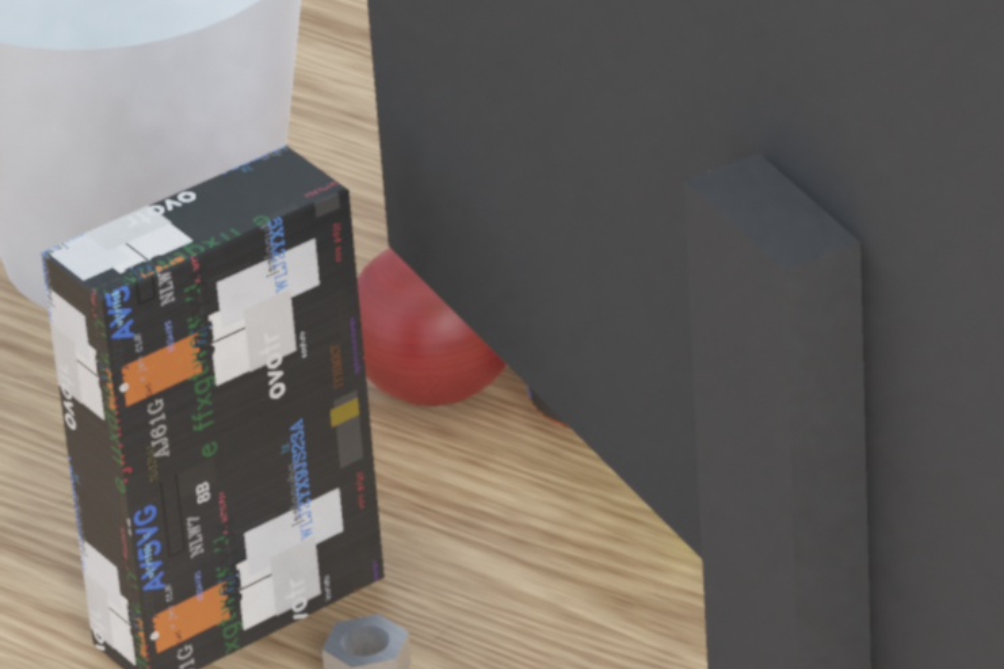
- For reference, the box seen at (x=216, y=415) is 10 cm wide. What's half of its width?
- 5 cm.
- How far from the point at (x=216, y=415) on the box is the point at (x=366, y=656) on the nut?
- 10 cm.
